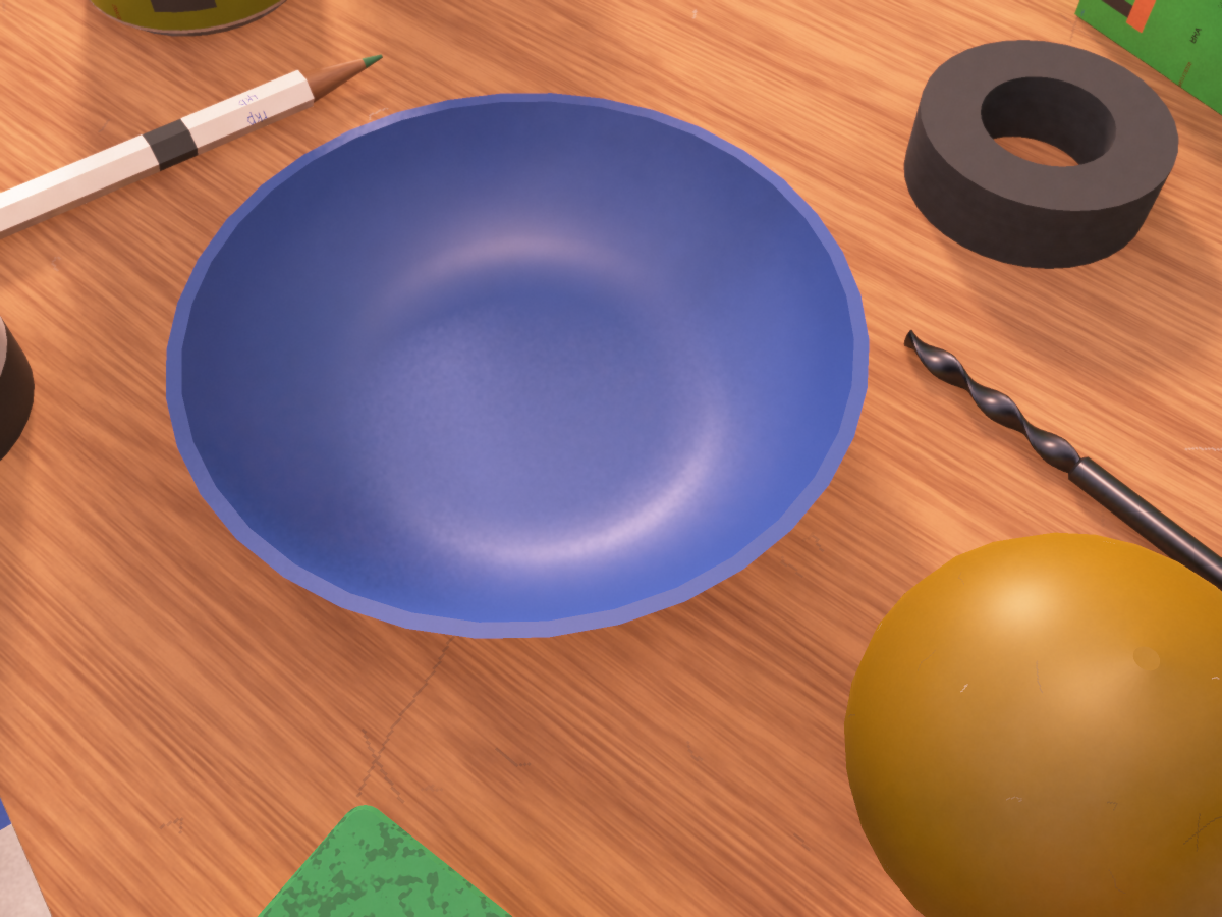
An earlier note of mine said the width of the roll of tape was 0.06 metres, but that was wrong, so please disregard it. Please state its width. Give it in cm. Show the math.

Distance ~ 28.1 cm
Opposite edges: (914, 119), (1160, 189)
Span in the image = sqrt((1160 - 914)**2 + (189 - 119)**2) = 256 px
Focal length ~ 1200 px
Actual span = distance * span in the image / focal length = 28.1 * 256 / 1200 = 6.0 cm
